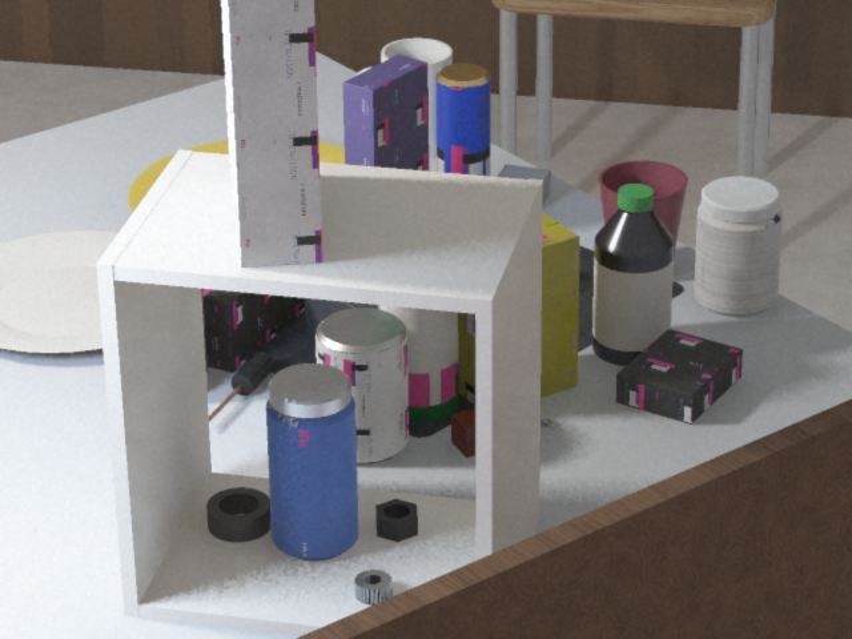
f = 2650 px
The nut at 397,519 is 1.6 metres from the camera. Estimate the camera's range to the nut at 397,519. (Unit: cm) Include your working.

Distance from the camera = 160.0 cm (as stated)
So the depth is 160.0 cm.
